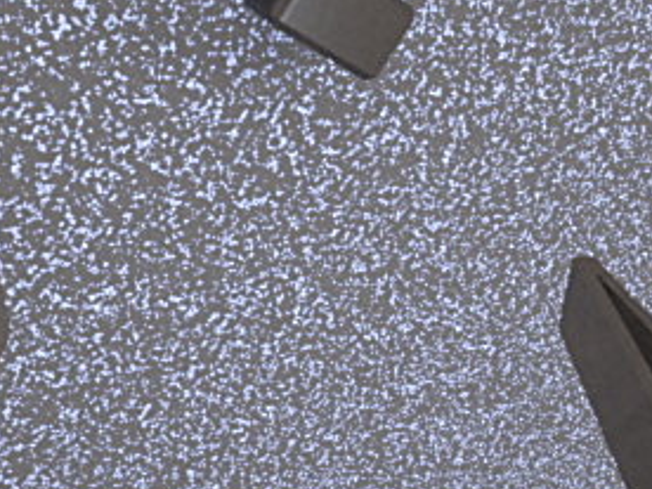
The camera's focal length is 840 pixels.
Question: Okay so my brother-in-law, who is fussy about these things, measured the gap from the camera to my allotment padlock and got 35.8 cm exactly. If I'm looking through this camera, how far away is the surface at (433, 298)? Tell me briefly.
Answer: Relative to the camera, the surface at (433, 298) sits at a depth of 35.2 cm.

